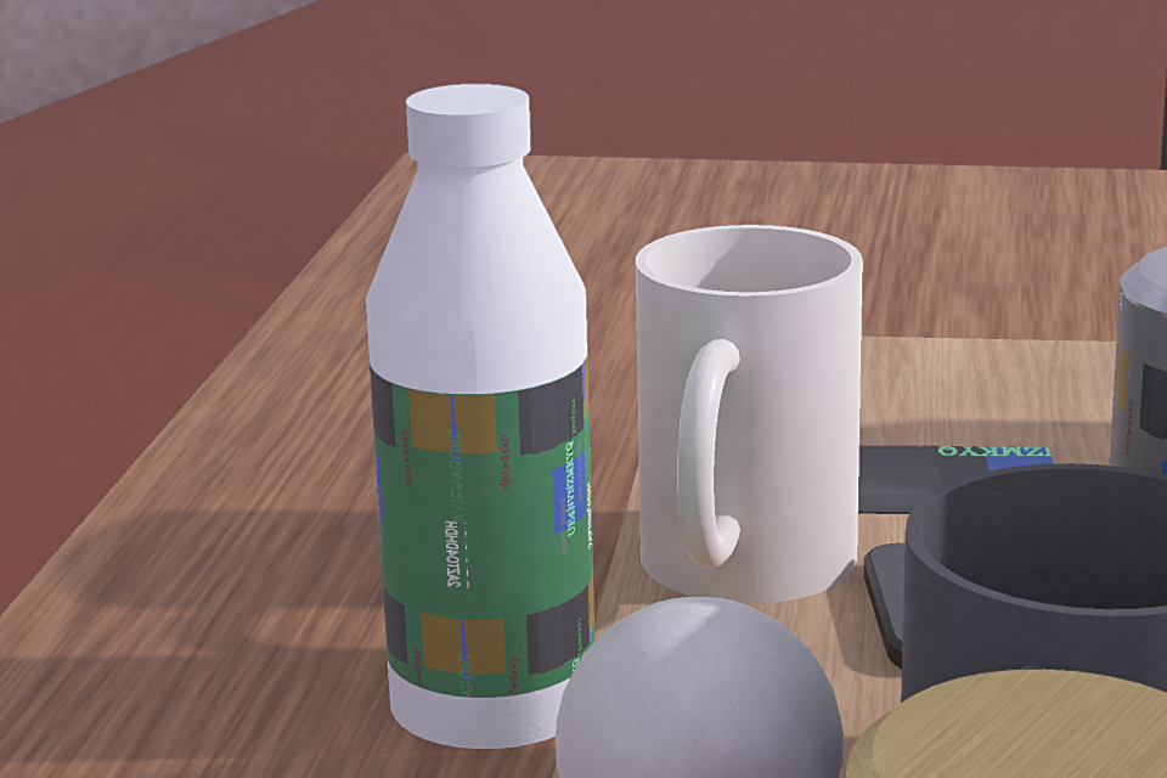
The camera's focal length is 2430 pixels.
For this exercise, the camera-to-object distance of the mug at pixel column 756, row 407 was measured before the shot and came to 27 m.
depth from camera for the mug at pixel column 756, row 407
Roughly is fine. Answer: It looks closer to 27 in, so I'd double-check that 27 m.
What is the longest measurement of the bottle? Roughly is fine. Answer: 7 in.
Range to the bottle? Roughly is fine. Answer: 24 in.
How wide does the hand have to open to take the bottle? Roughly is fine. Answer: 2 in.
